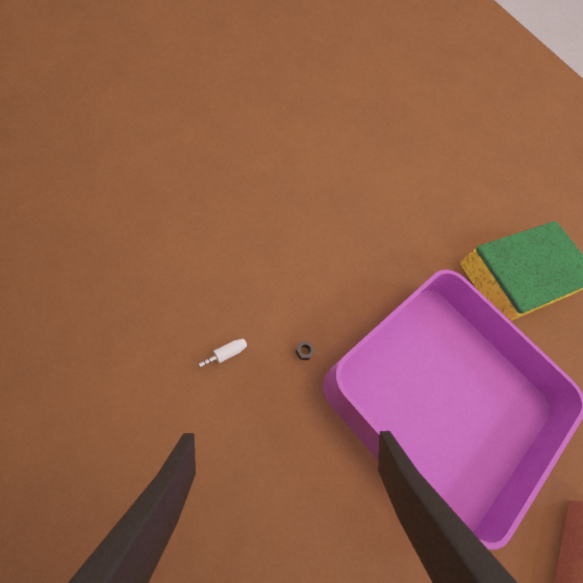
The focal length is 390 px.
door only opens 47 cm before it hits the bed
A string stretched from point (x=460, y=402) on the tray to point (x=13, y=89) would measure 49 cm.
